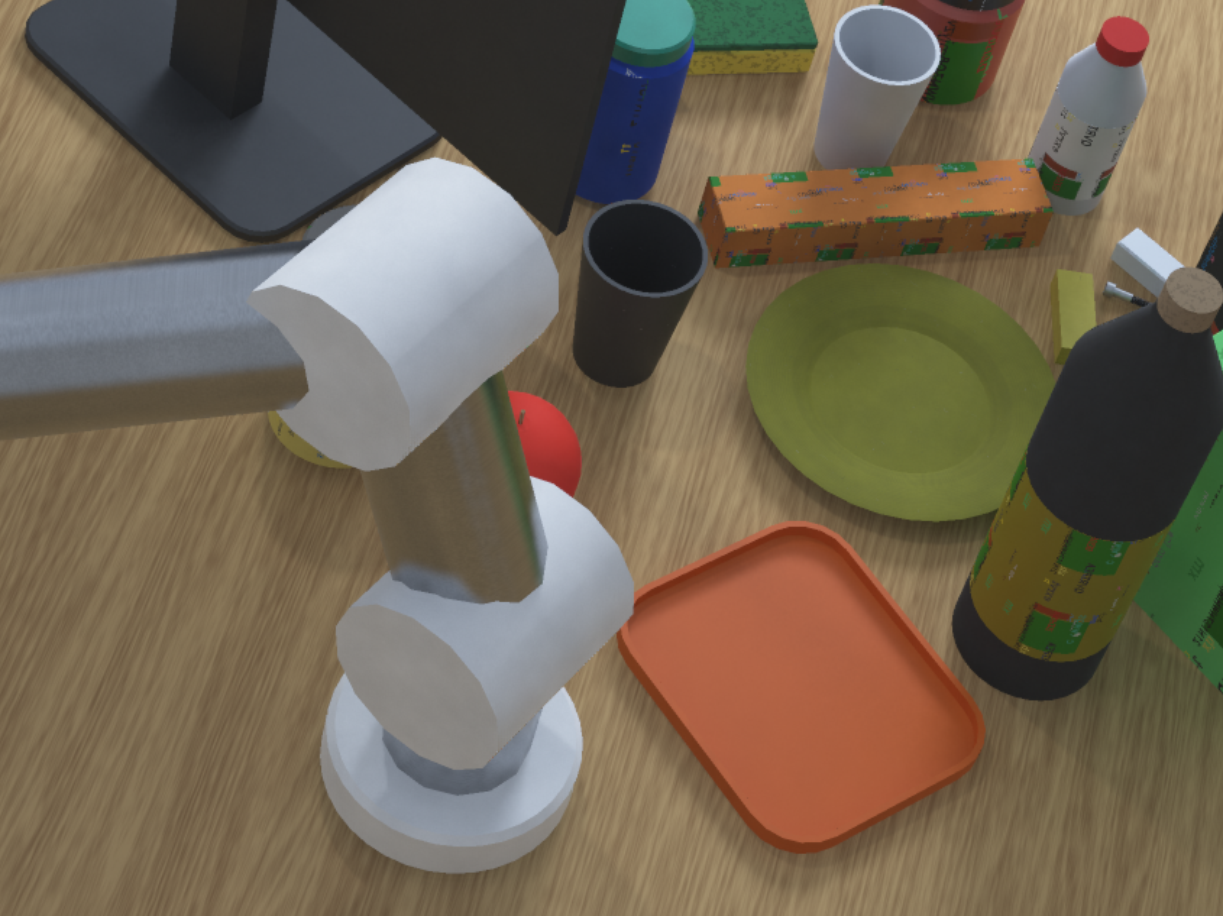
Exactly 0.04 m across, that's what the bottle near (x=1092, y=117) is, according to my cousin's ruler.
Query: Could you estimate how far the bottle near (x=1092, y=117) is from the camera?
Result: The depth is 1.62 m.
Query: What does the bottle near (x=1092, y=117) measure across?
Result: 0.04 m wide.
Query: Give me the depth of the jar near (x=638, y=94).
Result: The depth is 1.54 m.
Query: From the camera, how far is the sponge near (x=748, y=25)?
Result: The depth is 1.67 m.
